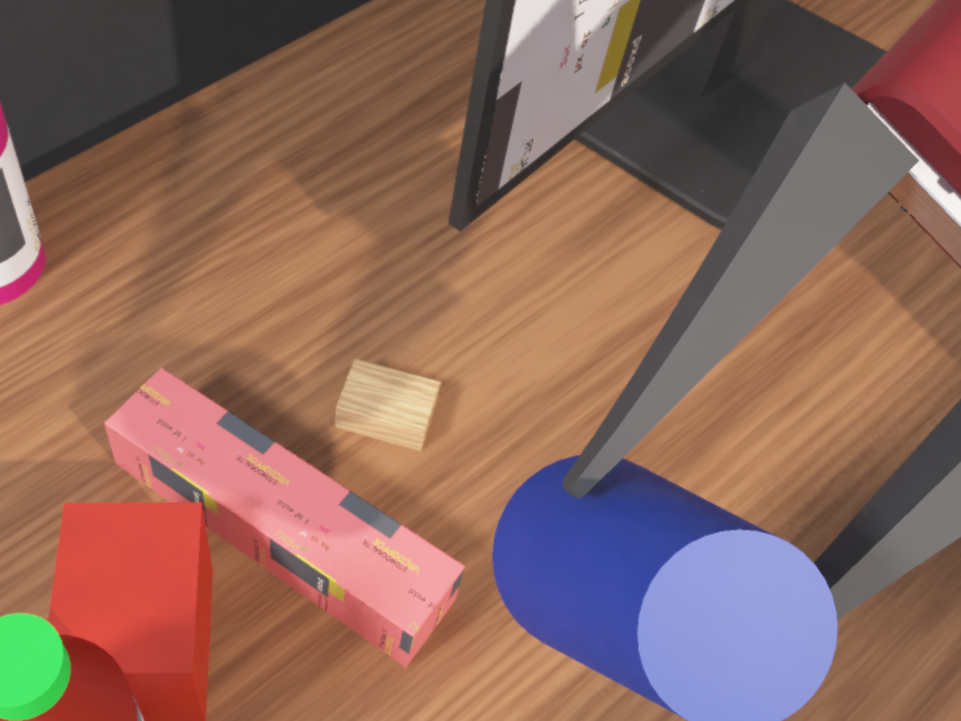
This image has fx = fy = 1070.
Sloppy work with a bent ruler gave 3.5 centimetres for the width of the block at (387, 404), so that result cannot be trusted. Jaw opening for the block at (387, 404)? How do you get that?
Depth ~ 56.9 cm
Edge pixels: (343, 391), (430, 416)
Size in pixels = sqrt((430 - 343)**2 + (416 - 391)**2) = 91 px
True size = depth * size in pixels / focal length = 56.9 * 91 / 1070 = 4.8 cm
